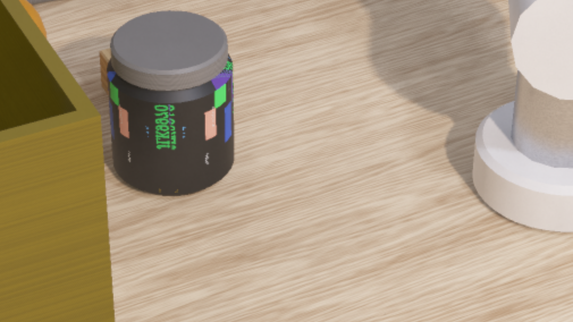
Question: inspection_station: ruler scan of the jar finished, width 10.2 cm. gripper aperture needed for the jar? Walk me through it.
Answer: Real span = 10.2 cm (your figure)
There's nothing to calculate: the width is 10.2 cm.
